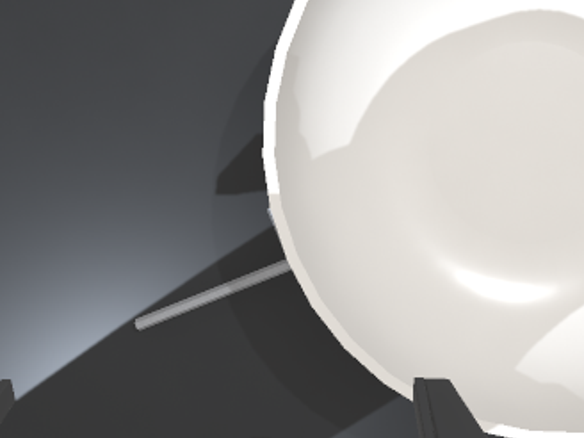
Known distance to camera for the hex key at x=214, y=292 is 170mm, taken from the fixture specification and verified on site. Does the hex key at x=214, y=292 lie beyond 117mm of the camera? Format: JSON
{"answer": true}
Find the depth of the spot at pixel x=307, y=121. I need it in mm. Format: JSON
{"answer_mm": 148}
